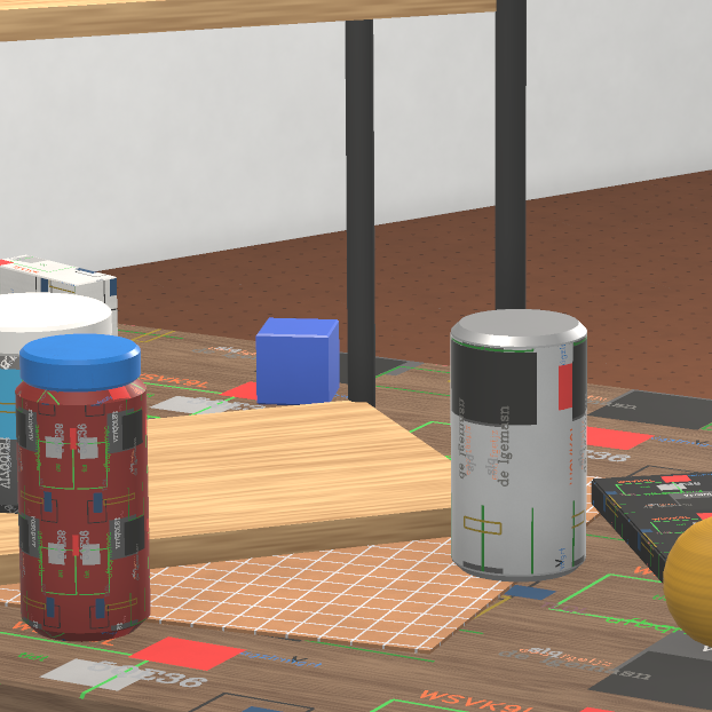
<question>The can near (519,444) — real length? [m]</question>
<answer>Around 0.13 m</answer>
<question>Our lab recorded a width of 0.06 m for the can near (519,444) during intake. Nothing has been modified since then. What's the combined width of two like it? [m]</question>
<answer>0.12 m</answer>
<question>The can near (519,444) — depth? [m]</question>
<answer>Around 1.82 m</answer>
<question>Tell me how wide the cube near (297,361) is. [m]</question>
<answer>Around 0.04 m</answer>
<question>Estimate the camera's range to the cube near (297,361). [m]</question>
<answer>Around 2.15 m</answer>
